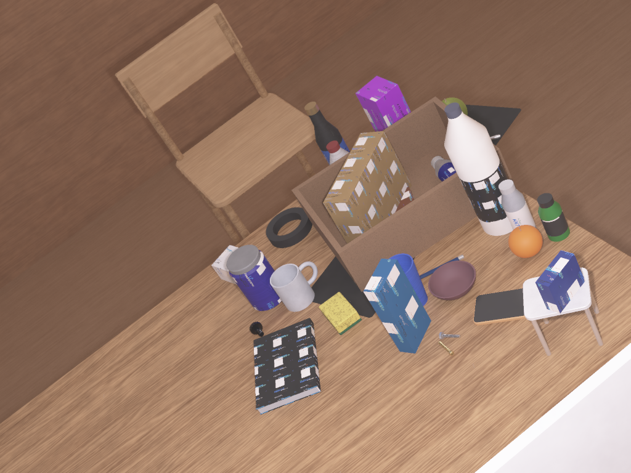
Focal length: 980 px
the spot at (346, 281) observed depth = 7 ft
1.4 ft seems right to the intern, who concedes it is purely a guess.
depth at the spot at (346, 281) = 7 ft
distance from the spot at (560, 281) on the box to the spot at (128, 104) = 9.7 ft
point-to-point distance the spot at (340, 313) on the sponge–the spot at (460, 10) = 8.5 ft
